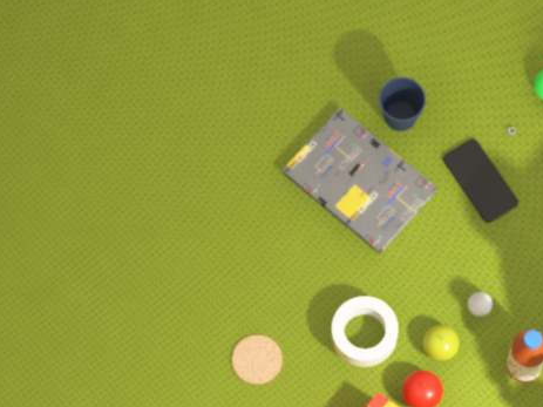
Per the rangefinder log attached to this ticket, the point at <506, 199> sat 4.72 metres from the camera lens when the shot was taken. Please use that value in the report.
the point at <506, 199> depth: 4.72 metres.
